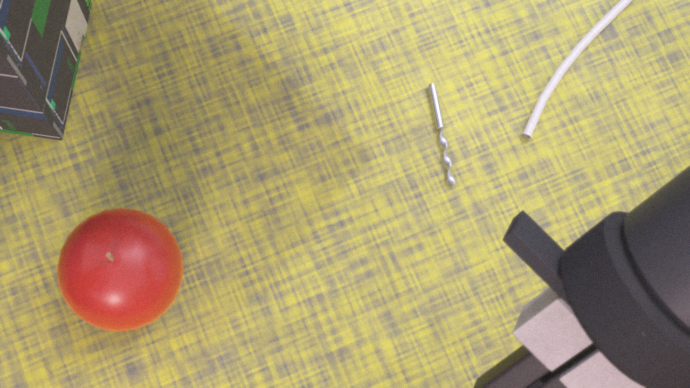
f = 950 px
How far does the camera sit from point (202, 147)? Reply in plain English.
Relative to the camera, point (202, 147) sits at a depth of 56 centimeters.

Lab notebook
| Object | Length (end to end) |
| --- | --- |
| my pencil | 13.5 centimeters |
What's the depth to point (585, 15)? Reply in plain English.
Measured from the camera, point (585, 15) is 60 centimeters away.

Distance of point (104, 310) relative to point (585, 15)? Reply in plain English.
The vector from point (585, 15) to point (104, 310) has a length of 34.5 centimeters.

